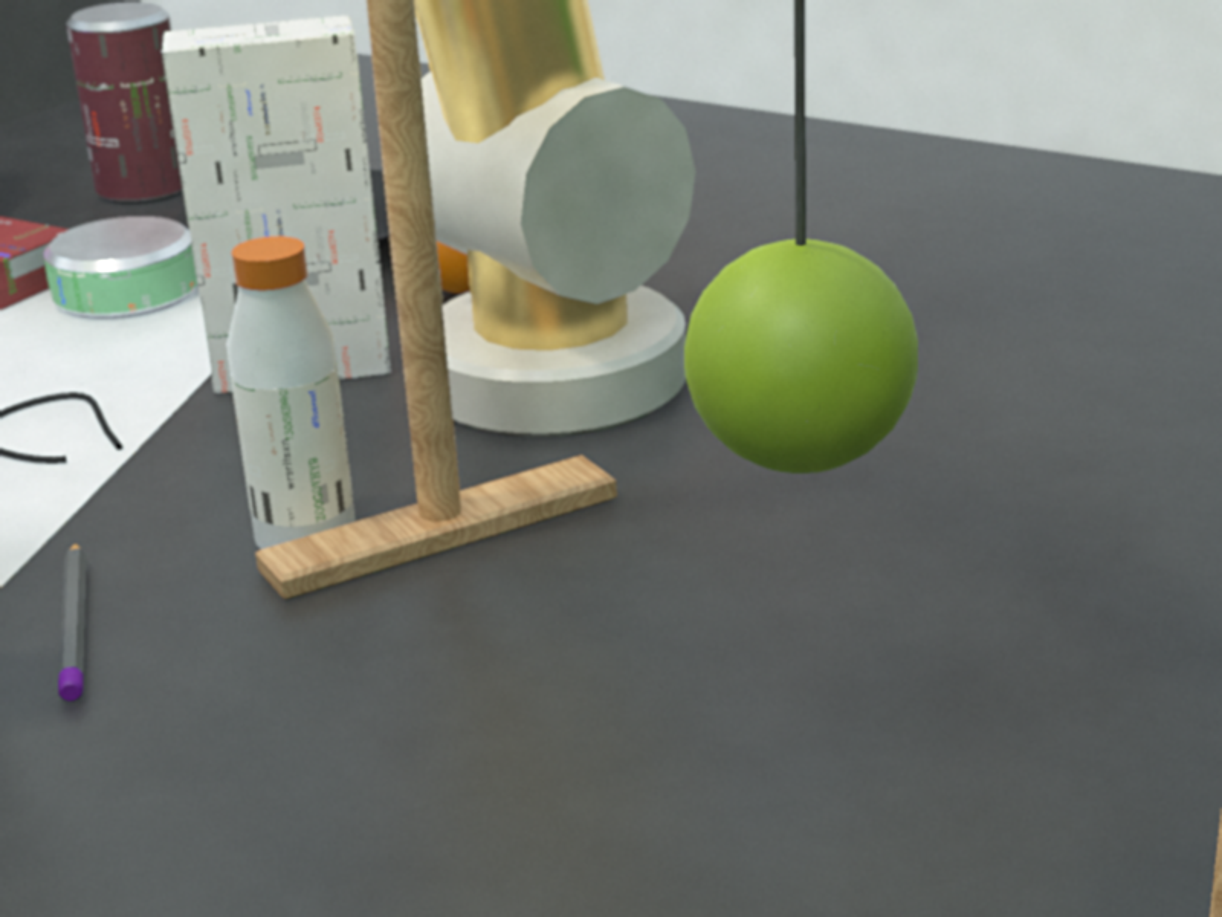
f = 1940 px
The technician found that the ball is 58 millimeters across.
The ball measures 58 millimeters across.
